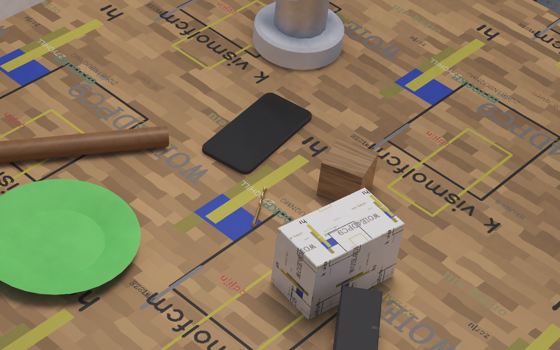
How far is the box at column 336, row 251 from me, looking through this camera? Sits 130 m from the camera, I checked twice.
That 130 m doesn't fit this picture. I'd estimate 130 cm.
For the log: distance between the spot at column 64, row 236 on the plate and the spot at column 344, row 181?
32 cm
